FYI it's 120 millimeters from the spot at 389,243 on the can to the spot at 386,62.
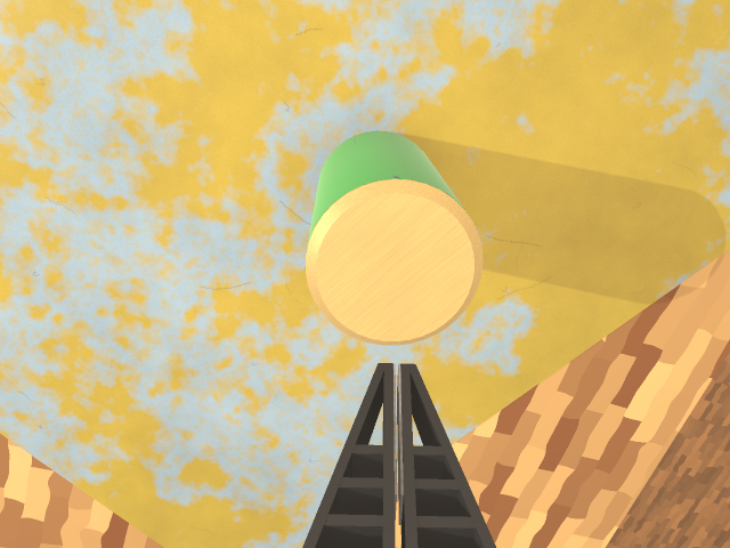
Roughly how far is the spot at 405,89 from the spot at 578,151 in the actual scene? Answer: 92 millimeters
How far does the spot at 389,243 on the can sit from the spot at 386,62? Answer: 120 millimeters
